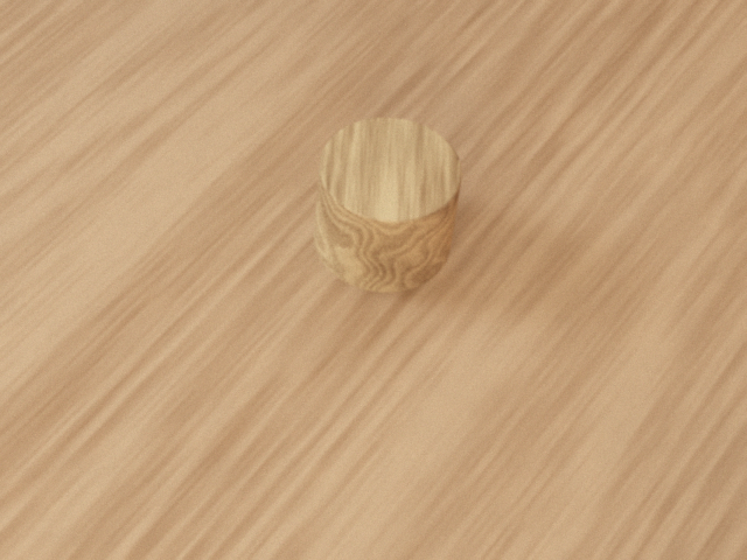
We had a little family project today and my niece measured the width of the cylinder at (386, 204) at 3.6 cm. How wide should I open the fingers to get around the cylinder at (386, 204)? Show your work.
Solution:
True span ≈ 3.6 cm (as stated)
Answer: 3.6 cm
